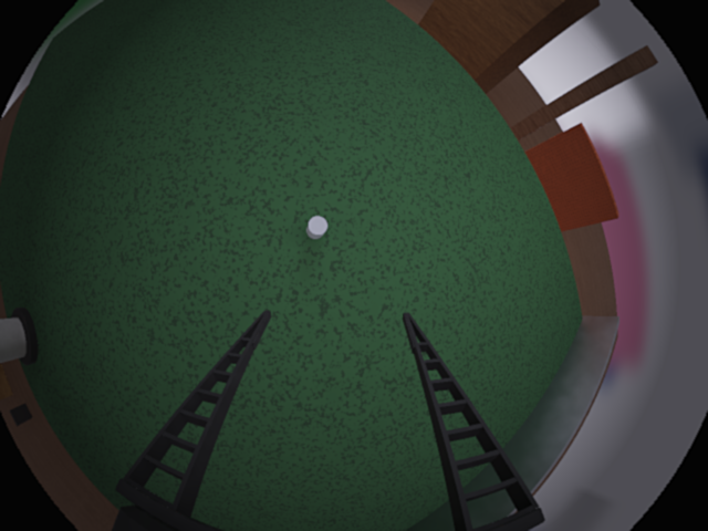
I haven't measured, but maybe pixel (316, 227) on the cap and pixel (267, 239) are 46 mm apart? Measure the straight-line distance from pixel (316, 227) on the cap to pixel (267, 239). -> Just about 53 mm.
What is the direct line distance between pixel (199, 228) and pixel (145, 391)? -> Estimated: 200 mm.
